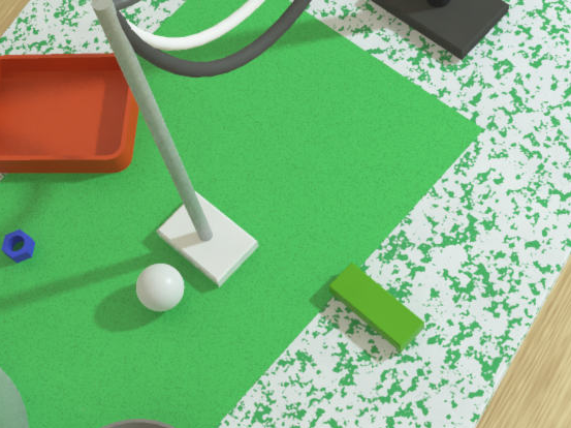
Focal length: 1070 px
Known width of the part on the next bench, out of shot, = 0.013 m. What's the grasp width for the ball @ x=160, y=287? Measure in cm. 4.1cm.
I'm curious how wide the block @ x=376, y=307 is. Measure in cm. 3.3cm.
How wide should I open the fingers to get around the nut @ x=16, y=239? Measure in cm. 3.2cm.
